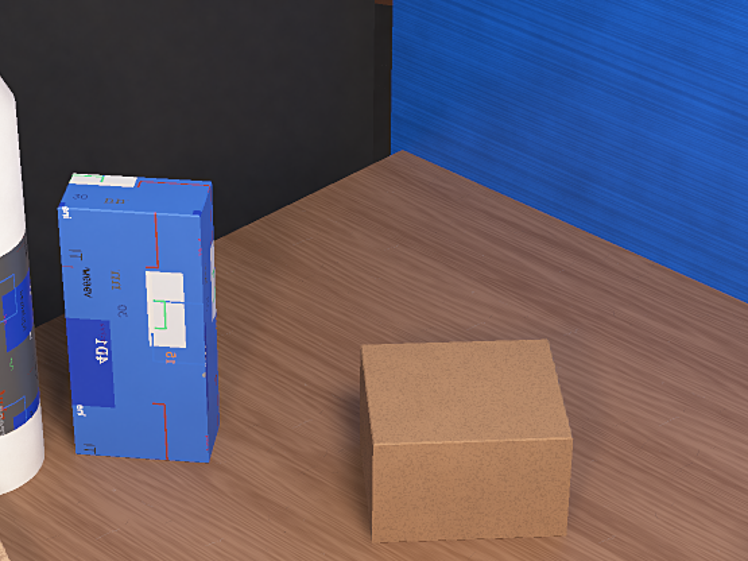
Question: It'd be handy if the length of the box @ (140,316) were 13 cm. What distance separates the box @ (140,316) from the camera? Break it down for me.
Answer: Real size ≈ 17.3 cm
Edges: (134, 176), (143, 458)
Size in the image = √((143 − 134)² + (458 − 176)²) = 282 px
Focal length ≈ 2400 px
Distance = focal length × real size ÷ size in the image = 2400 × 17.3 ÷ 282 = 147.2 cm
